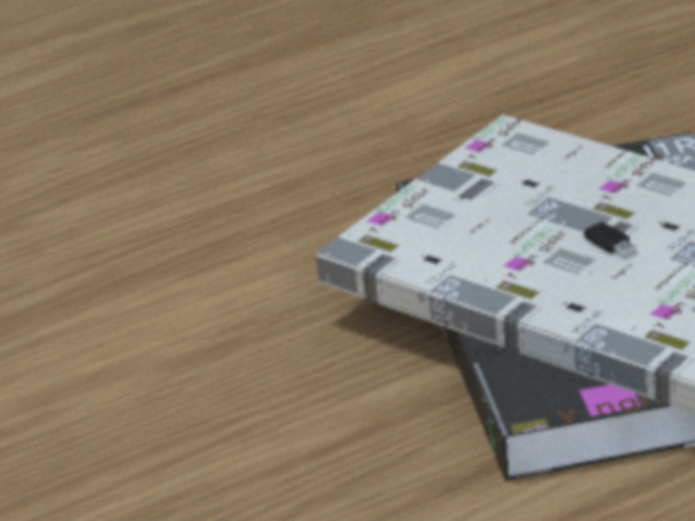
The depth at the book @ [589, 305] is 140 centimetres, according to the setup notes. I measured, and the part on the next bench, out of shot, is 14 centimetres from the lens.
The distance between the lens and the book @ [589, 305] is 140 centimetres.
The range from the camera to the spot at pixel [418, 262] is 145.4 centimetres.
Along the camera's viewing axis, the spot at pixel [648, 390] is 135.3 centimetres out.
